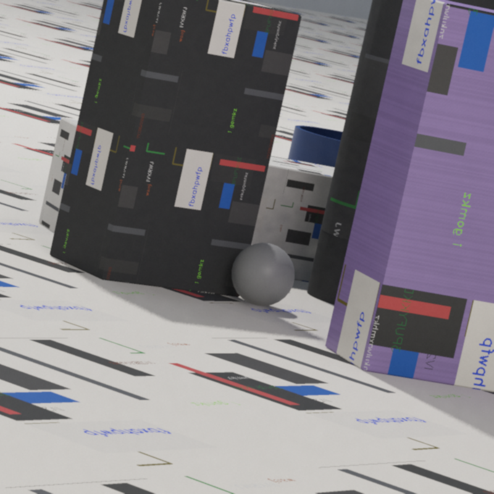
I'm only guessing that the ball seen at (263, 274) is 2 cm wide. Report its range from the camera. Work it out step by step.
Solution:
Physical span ~ 3.5 cm
Edge pixels: (231, 274), (294, 274)
Span in pixels = 294 - 231 = 63 px
Focal length ~ 2930 px
Distance = focal length * physical span / span in pixels = 2930 * 3.5 / 63 = 162.8 cm
